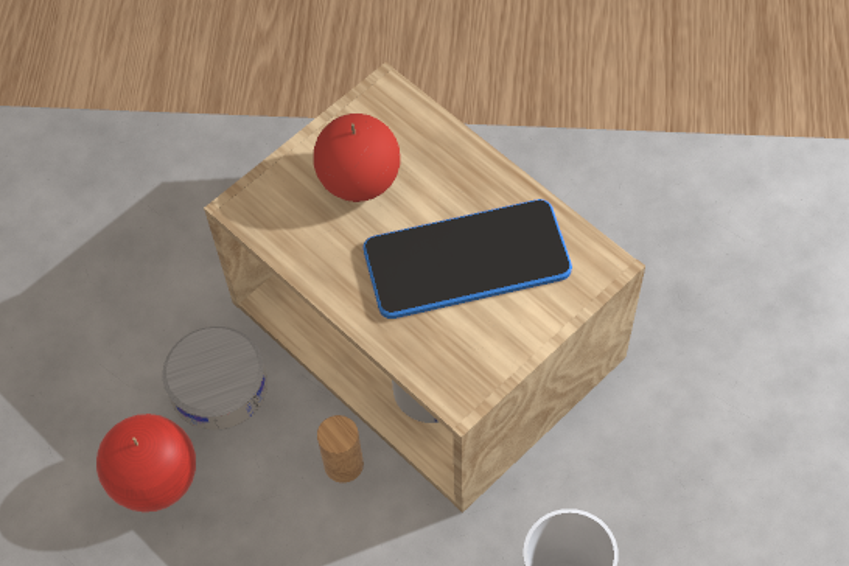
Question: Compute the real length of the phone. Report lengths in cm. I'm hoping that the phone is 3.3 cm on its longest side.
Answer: 15 cm

